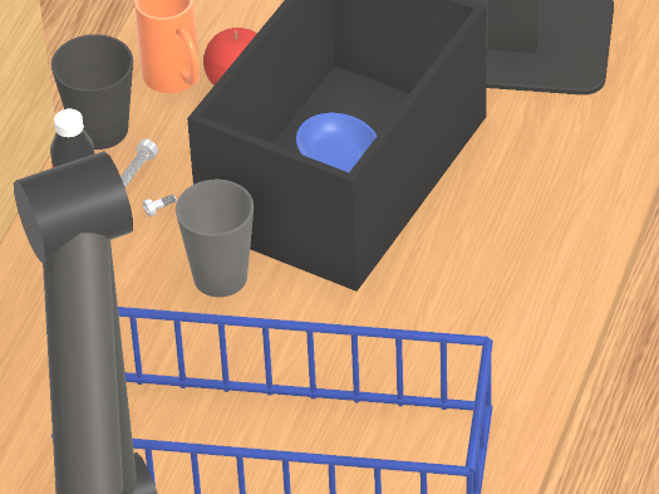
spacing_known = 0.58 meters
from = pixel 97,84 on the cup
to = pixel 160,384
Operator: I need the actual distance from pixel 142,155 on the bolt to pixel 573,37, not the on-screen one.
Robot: 0.71 meters
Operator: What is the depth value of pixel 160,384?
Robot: 4.86 meters
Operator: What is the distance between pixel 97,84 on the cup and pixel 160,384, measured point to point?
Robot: 0.58 meters
